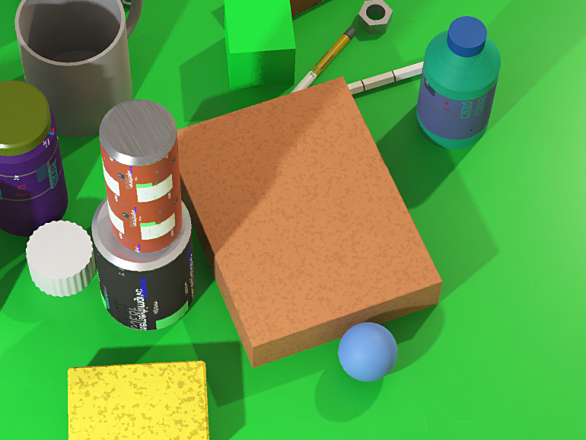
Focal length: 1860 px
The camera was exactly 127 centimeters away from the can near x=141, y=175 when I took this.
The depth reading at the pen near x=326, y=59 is 158 centimeters.
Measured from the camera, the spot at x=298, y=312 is 143 centimeters away.
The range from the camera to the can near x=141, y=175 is 127 centimeters.
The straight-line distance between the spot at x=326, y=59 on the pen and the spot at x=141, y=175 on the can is 36 centimeters.
